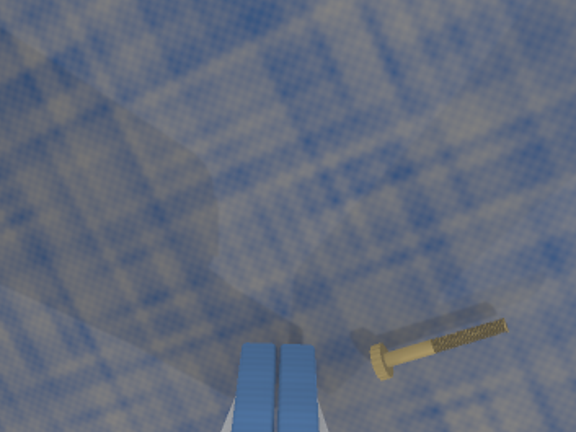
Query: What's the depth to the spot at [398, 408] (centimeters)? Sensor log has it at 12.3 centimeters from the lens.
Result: 12.3 centimeters.
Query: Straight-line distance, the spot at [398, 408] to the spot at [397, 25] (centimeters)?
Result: About 6.4 centimeters.
